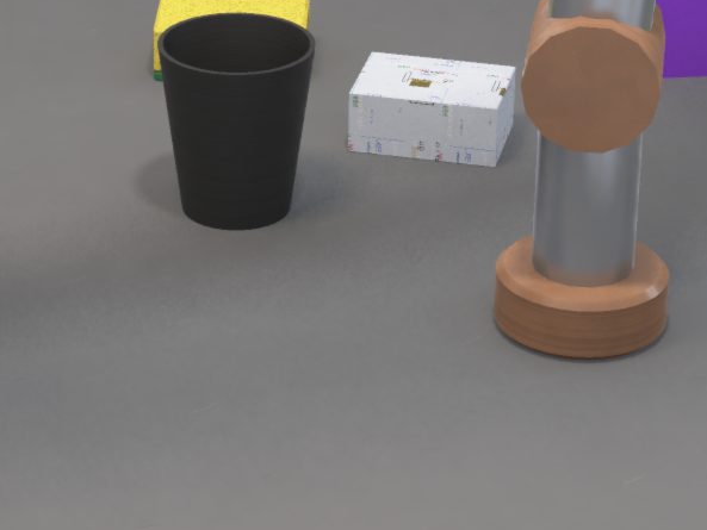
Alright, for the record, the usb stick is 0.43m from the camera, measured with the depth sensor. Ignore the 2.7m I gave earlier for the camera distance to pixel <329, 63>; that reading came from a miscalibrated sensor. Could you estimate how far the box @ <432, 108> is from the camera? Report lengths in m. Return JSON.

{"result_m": 1.81}

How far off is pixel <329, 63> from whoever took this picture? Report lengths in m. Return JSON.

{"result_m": 1.95}

